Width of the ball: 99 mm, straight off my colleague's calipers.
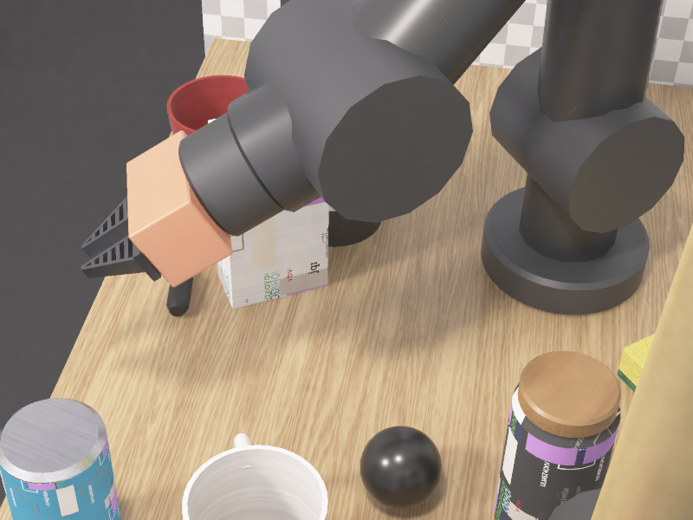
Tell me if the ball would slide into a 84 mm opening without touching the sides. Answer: no
